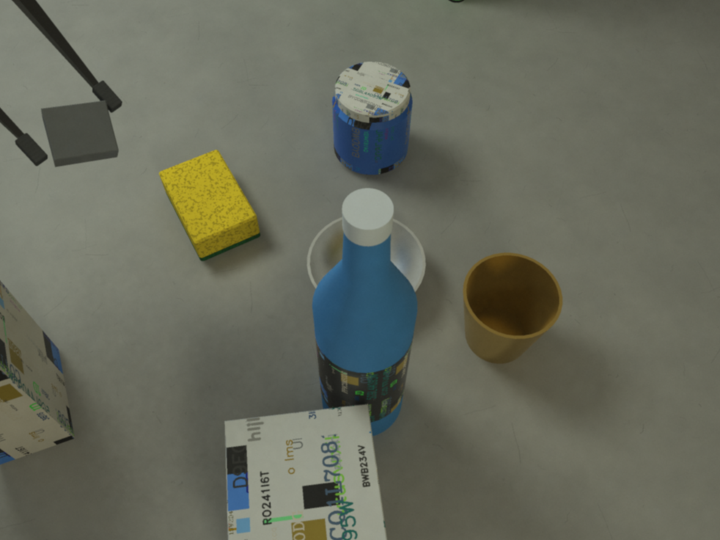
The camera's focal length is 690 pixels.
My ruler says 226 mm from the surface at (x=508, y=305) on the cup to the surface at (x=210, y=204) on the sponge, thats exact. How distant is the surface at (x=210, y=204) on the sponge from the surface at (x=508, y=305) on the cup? 226 mm
